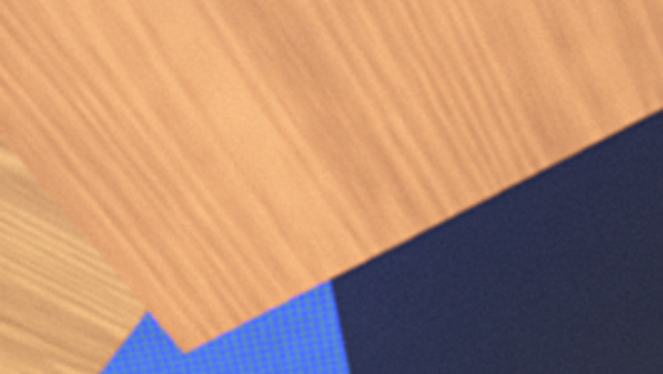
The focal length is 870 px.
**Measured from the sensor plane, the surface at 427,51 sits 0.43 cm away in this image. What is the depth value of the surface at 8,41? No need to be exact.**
0.4 m

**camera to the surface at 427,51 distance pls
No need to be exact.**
Roughly 0.43 m. The 0.43 cm figure must have the wrong number or unit.

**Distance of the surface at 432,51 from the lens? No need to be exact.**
0.43 m

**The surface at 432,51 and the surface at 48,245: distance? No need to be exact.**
0.22 m

